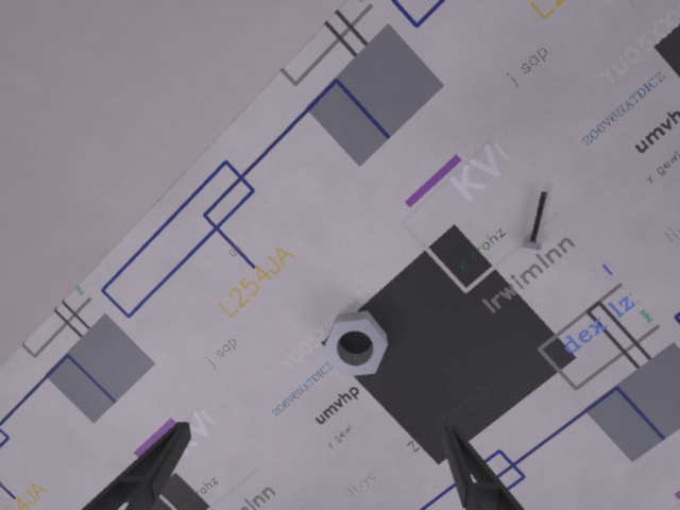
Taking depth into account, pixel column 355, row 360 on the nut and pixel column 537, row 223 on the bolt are 12.8 cm apart.
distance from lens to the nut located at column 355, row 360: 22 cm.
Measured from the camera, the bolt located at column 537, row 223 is 20.6 cm away.
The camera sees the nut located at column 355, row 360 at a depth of 22 cm.
